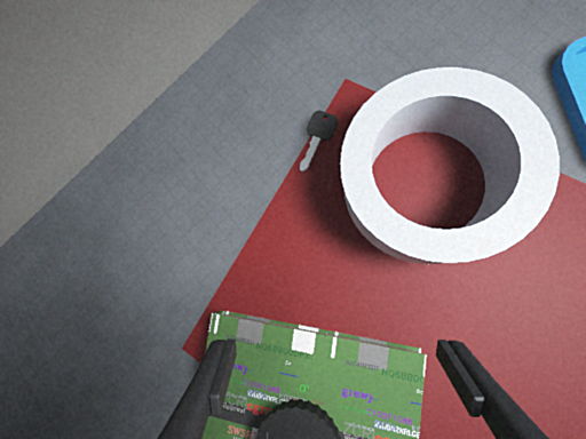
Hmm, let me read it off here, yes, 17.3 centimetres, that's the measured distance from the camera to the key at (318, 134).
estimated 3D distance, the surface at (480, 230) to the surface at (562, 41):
12 centimetres
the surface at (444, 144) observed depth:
16.2 centimetres
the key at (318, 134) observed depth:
17.3 centimetres
